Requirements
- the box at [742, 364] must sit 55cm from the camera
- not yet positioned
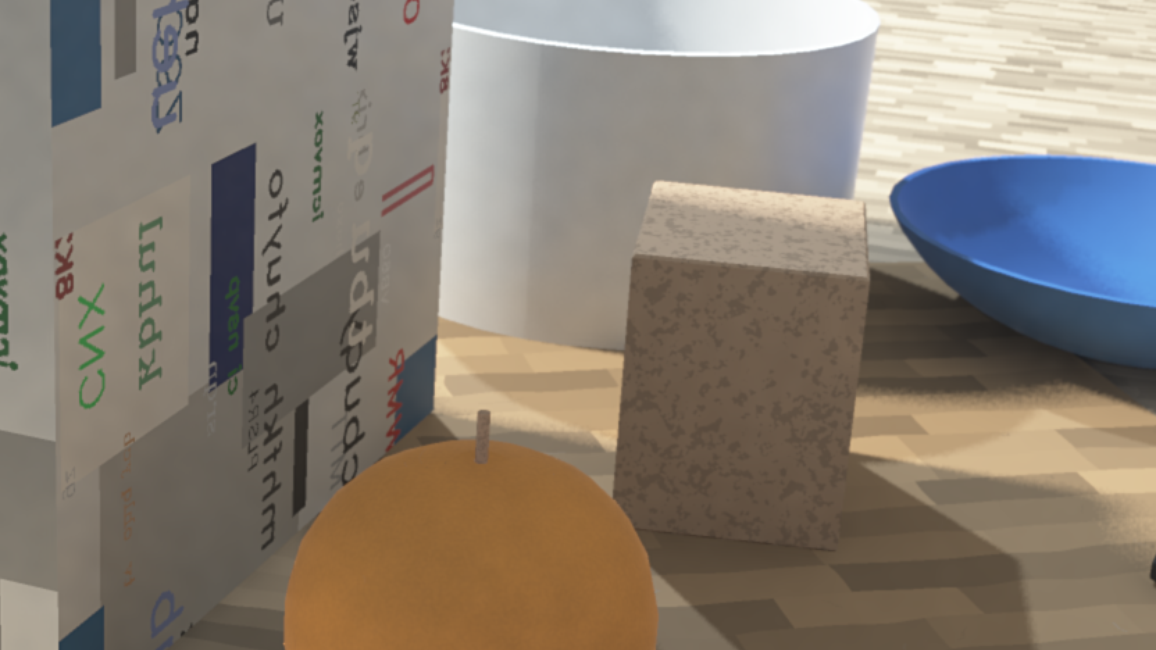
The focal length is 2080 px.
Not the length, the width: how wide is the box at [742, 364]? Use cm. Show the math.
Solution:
Depth ≈ 51.0 cm
Edge pixels: (624, 352), (858, 377)
Size in the image = √((858 − 624)² + (377 − 352)²) = 235 px
True size = depth × size in the image / focal length = 51.0 × 235 / 2080 = 5.8 cm
